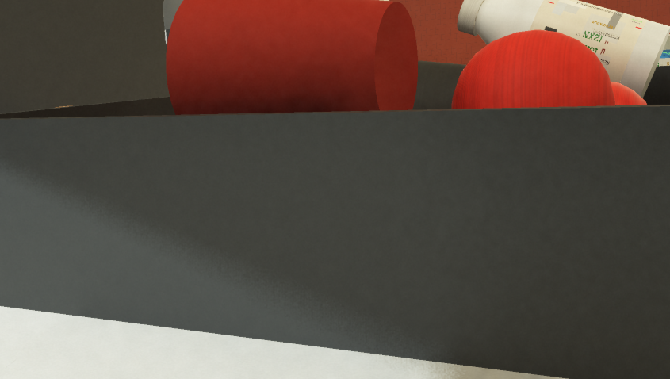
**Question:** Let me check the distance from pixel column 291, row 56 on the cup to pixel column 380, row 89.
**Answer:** approximately 4cm

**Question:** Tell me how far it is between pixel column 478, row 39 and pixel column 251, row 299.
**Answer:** approximately 129.6cm

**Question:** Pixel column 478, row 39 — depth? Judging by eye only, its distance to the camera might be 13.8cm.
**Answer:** approximately 145cm

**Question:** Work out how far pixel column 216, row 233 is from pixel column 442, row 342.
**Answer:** approximately 8.2cm

